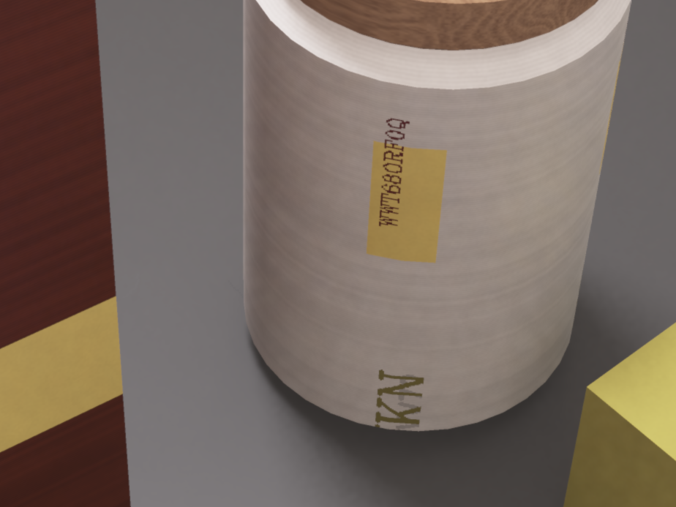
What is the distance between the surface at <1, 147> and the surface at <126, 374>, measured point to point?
About 143 mm apart.
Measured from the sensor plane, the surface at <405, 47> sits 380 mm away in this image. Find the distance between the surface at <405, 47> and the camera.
That's 380 mm.
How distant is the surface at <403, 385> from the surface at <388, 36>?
I get 96 mm.
